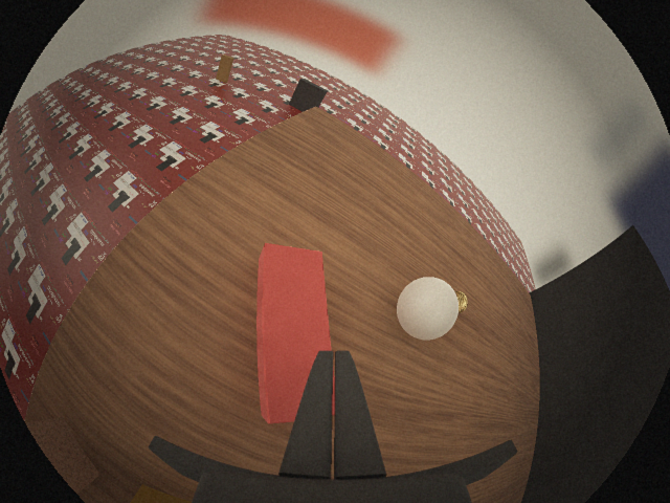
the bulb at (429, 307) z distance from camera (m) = 0.161
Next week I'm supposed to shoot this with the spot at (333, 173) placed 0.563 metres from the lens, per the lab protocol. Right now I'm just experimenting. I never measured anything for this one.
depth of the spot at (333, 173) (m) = 0.27
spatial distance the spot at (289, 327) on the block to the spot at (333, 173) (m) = 0.206
